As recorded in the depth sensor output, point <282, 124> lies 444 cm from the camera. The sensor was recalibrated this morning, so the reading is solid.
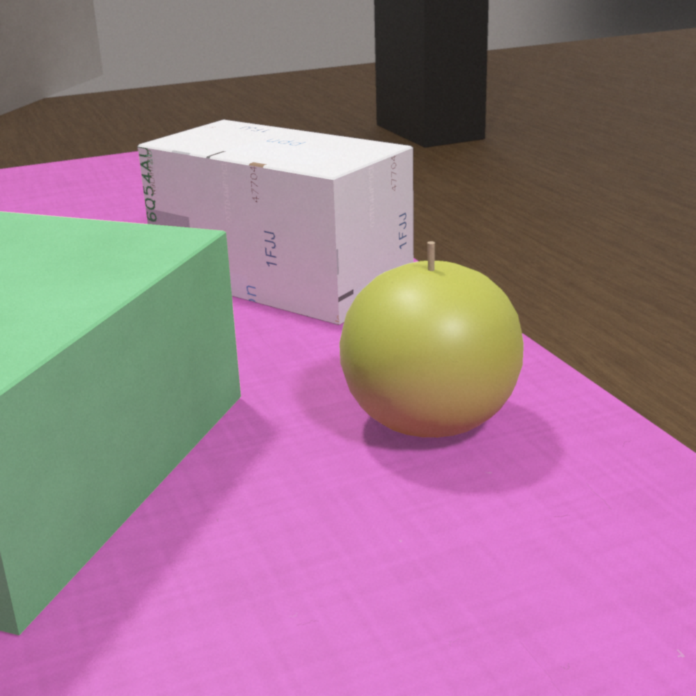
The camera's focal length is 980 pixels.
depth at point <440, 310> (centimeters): 38
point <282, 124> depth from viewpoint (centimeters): 444
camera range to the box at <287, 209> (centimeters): 51
